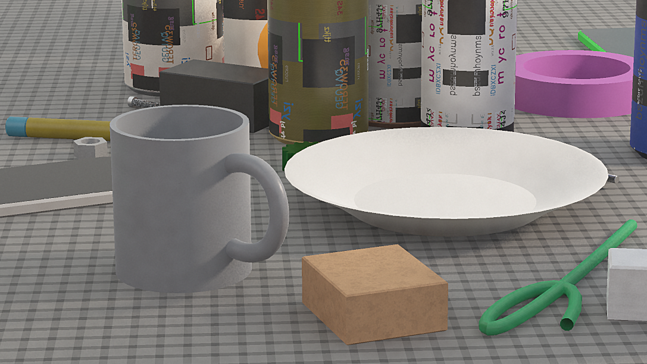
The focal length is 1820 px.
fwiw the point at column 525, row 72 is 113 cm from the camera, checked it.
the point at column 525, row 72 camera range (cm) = 113
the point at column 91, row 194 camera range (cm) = 94
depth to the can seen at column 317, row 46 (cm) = 103
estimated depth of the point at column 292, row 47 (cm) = 103
